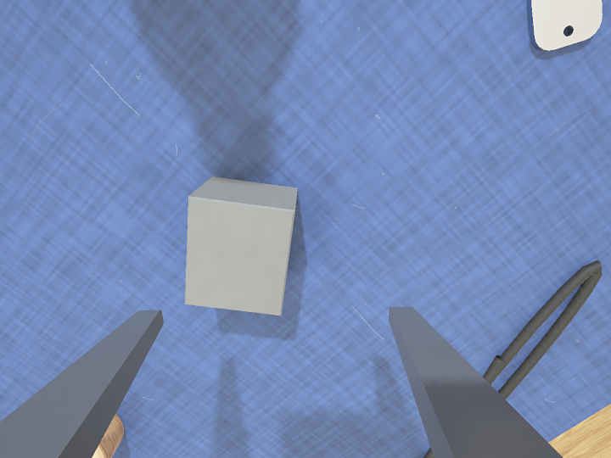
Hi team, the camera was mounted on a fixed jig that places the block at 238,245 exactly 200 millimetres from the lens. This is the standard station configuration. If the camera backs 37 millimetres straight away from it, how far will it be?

It works out to 237 millimetres.

